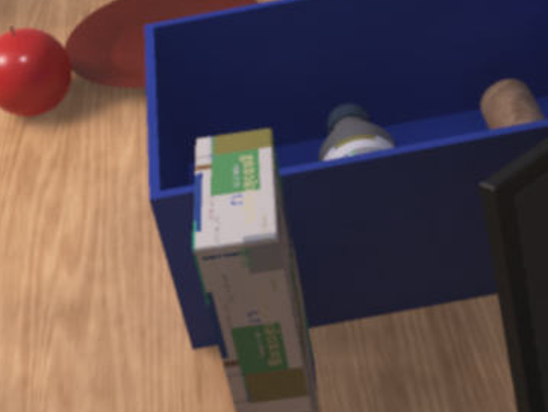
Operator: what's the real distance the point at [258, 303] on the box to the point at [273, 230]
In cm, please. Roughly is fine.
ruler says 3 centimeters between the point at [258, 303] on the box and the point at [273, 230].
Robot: 3 centimeters
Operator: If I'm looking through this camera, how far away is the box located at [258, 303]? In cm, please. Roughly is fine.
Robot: 37 centimeters
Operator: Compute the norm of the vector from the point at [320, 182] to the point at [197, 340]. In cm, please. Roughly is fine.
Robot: 10 centimeters
